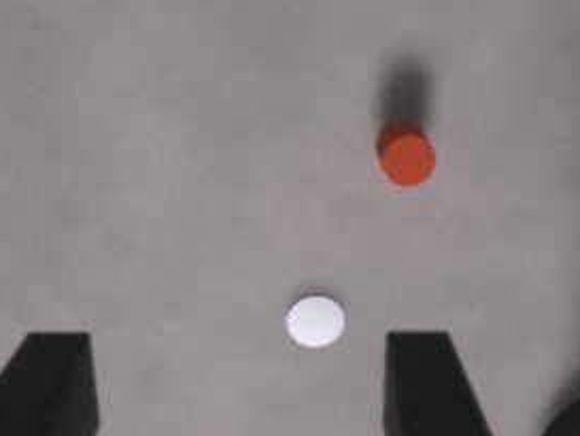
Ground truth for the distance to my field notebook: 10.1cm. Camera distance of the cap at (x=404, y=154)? 29.3cm
